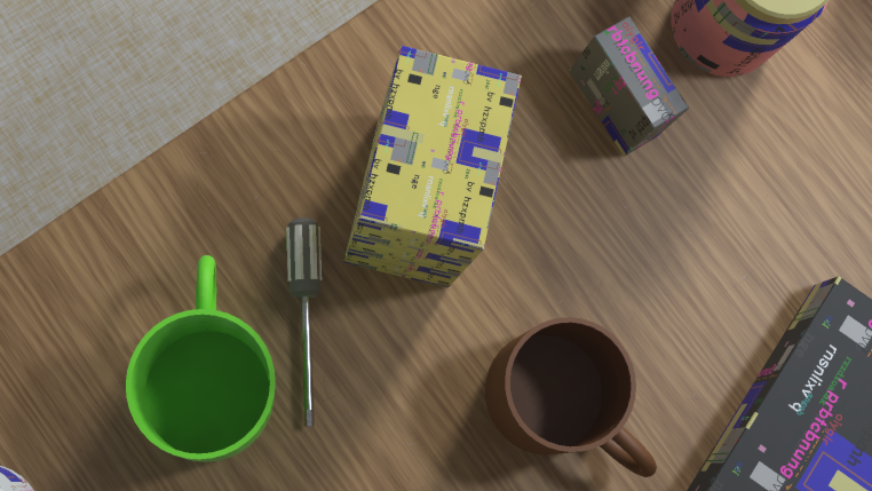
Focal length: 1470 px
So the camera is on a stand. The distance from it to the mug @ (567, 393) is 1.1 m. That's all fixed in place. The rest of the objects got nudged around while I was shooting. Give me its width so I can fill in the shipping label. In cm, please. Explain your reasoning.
Distance ≈ 110.0 cm, as given
Edges: (489, 371), (633, 402)
Span in the image = √((633 - 489)² + (402 - 371)²) = 147 px
Actual span = distance · span in the image / focal length = 110.0 · 147 / 1470 = 11.0 cm
